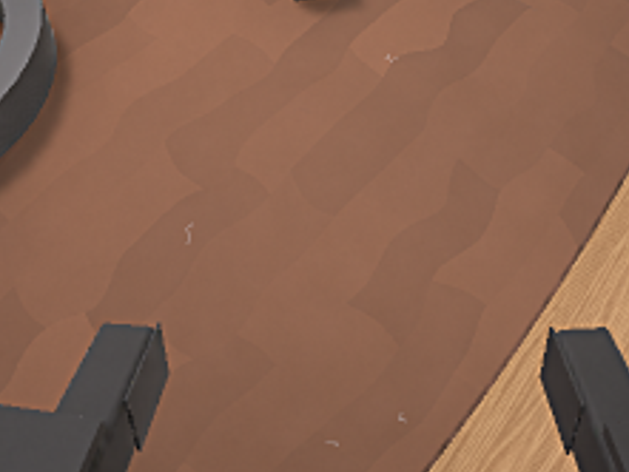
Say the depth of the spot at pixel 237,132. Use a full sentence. The range from the camera to the spot at pixel 237,132 is 9.1 inches.
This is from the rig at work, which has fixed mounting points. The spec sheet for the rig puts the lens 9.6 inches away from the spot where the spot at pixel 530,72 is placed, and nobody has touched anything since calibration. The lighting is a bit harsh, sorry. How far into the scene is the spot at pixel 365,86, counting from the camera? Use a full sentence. Relative to the camera, the spot at pixel 365,86 sits at a depth of 9.3 inches.
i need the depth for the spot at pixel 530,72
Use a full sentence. Measured from the camera, the spot at pixel 530,72 is 9.6 inches away.
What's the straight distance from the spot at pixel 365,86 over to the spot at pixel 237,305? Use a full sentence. The Euclidean distance from the spot at pixel 365,86 to the spot at pixel 237,305 measures 3.7 inches.
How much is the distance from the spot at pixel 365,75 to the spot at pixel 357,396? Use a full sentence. Between the spot at pixel 365,75 and the spot at pixel 357,396, the distance is 4.7 inches.
